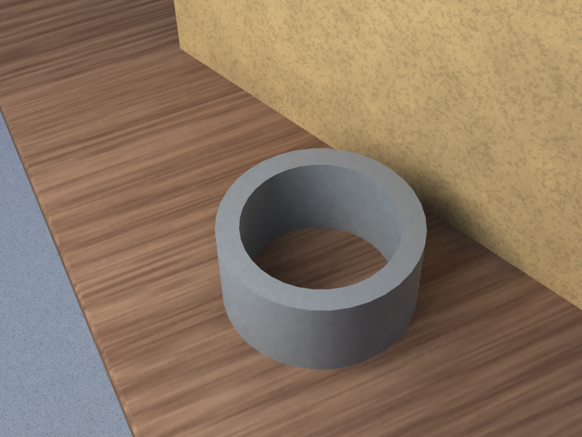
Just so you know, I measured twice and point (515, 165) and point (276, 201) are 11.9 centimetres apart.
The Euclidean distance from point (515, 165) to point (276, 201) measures 11.9 centimetres.
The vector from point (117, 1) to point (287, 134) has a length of 17.1 centimetres.
